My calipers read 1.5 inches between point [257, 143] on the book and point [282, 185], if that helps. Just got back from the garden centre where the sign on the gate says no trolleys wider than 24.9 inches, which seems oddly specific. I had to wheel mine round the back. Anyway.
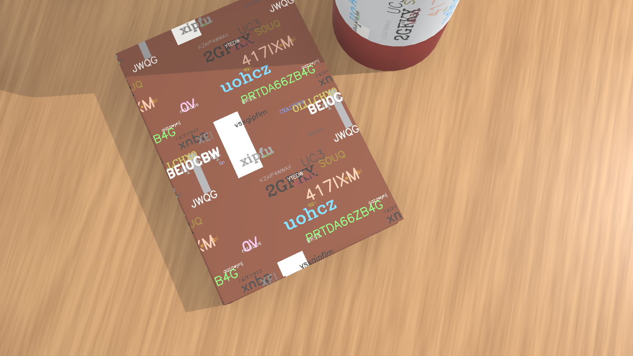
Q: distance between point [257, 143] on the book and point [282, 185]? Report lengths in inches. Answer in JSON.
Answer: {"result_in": 1.5}
